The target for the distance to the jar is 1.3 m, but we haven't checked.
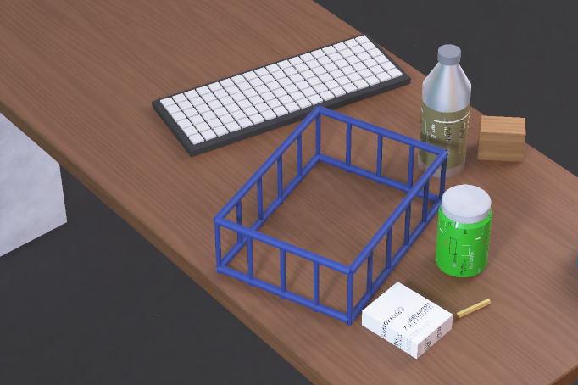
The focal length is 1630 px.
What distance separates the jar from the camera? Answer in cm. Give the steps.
Physical span ~ 12.0 cm
Edge pixels: (460, 277), (467, 184)
Span in pixels = sqrt((467 - 460)**2 + (277 - 184)**2) = 93 px
Distance from the camera = focal length * physical span / span in pixels = 1630 * 12.0 / 93 = 210.3 cm
